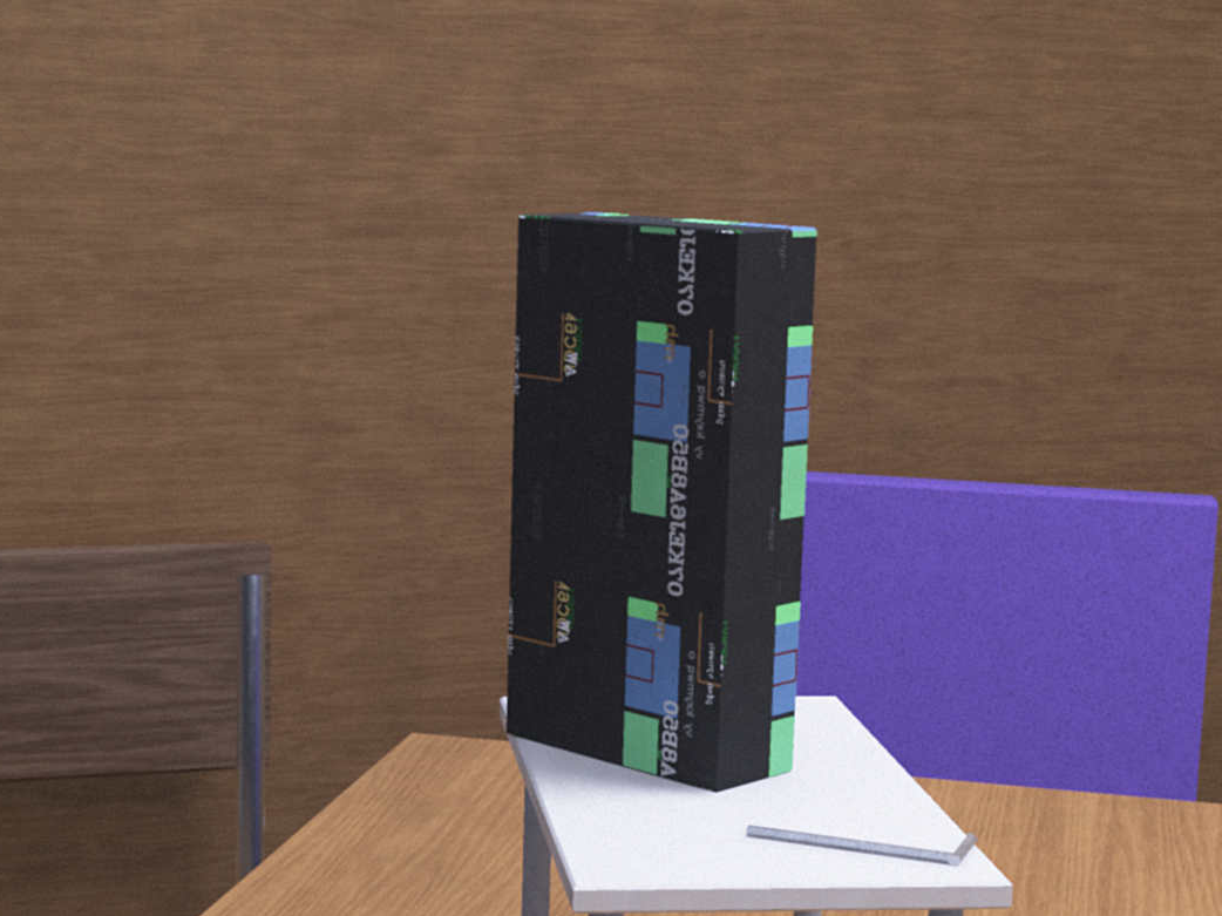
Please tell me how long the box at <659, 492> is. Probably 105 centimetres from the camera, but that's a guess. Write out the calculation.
Distance from the camera ≈ 75.3 cm
Edges: (643, 772), (668, 218)
Span in the image = √((668 - 643)² + (772 - 218)²) = 555 px
Focal length ≈ 2440 px
Real span = distance from the camera × span in the image / focal length = 75.3 × 555 / 2440 = 17.1 cm
